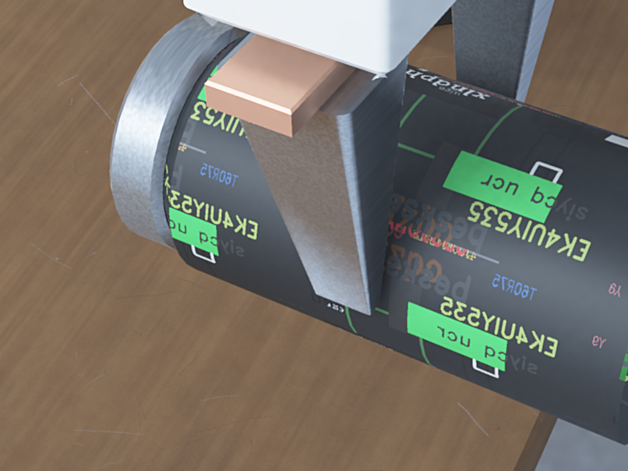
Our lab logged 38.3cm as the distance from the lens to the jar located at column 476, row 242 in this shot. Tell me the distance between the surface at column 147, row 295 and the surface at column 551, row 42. Around 25.2cm.
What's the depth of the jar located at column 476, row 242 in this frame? 38.3cm.
